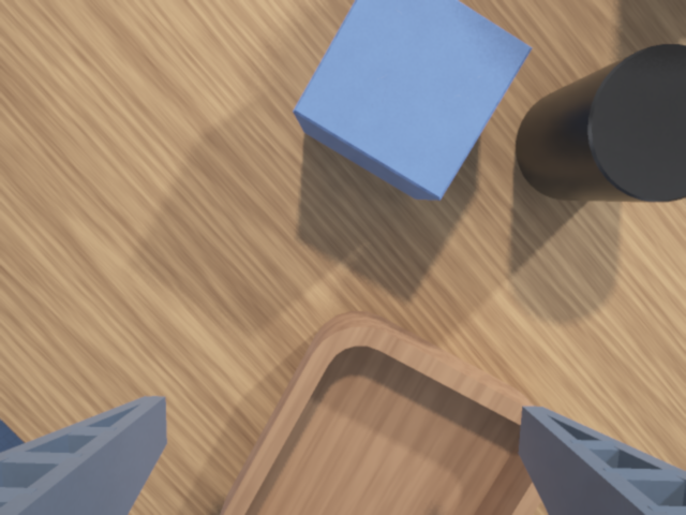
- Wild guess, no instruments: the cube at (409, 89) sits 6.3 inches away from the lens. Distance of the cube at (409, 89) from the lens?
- 5.6 inches
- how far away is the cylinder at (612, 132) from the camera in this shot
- 5.4 inches
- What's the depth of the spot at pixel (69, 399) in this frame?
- 8.1 inches
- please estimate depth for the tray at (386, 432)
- 8 inches
